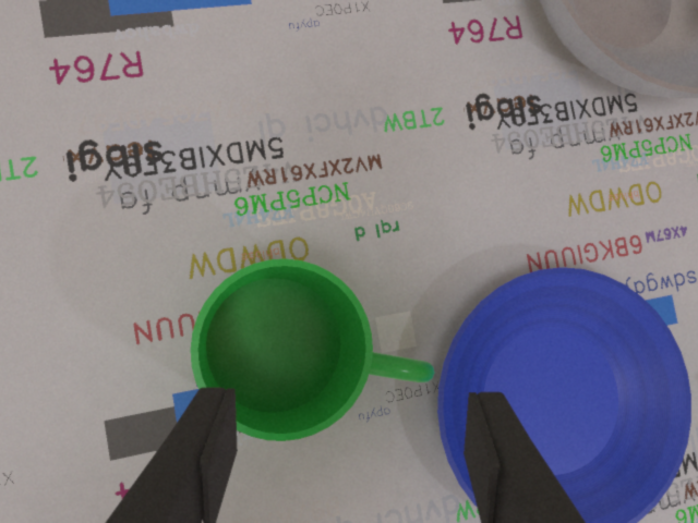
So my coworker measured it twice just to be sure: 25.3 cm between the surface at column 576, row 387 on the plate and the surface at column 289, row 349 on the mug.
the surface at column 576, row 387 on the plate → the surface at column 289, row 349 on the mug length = 25.3 cm
